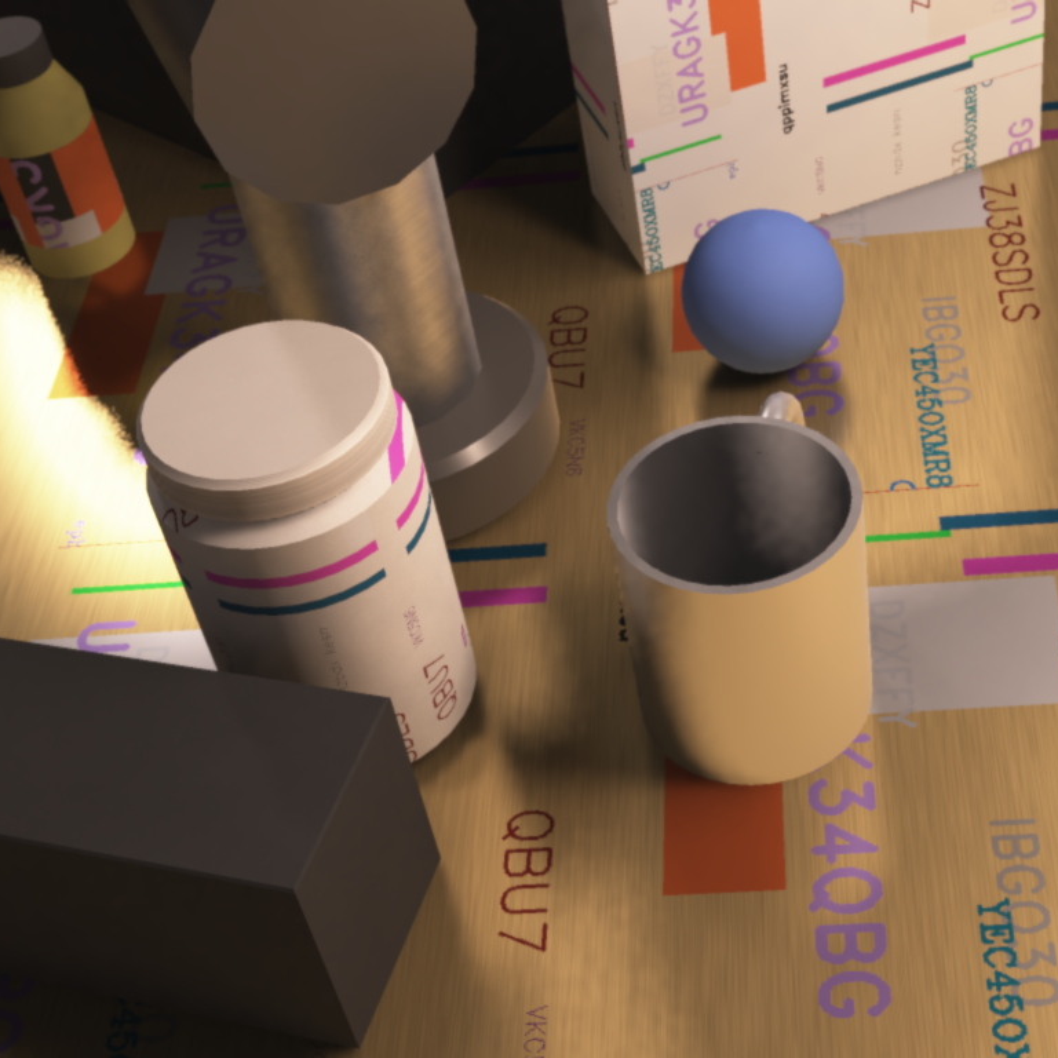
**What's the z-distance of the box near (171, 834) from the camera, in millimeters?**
Around 478 millimeters.

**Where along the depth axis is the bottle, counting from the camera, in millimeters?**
It's roughly 741 millimeters from the lens.

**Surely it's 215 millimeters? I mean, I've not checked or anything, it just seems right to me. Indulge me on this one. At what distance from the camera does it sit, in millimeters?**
It's 741 millimeters away.

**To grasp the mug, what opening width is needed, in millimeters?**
Close to 67 millimeters.

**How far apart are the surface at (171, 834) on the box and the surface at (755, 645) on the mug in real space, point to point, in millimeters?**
~158 millimeters

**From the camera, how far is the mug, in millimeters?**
Looks like 517 millimeters.

